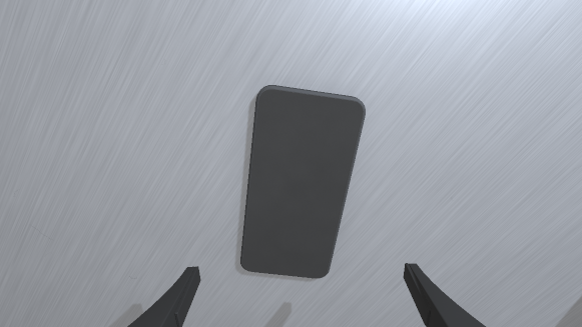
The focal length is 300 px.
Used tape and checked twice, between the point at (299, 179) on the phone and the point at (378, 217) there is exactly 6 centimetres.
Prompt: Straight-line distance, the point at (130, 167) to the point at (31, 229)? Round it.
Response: approximately 8 centimetres

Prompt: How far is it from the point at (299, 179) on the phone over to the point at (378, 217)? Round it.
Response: 6 centimetres

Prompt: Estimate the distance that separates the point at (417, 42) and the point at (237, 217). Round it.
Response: approximately 14 centimetres

